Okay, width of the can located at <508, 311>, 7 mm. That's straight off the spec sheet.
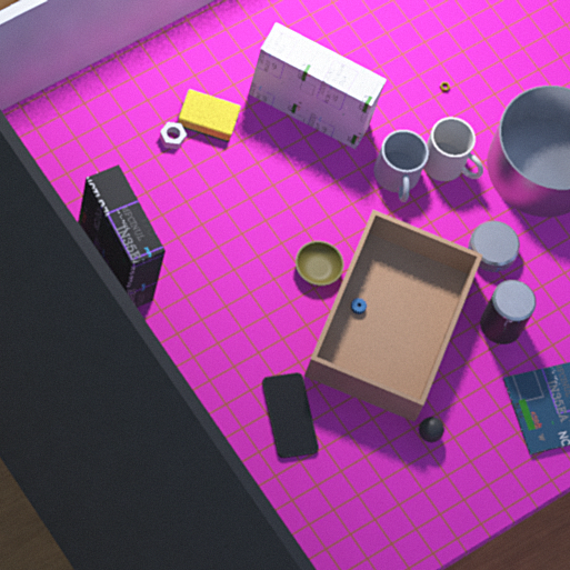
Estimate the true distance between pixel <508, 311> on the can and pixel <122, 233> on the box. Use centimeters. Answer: 66 cm
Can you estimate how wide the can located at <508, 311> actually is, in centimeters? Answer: That 7 mm doesn't fit this picture. I'd estimate 7 cm.
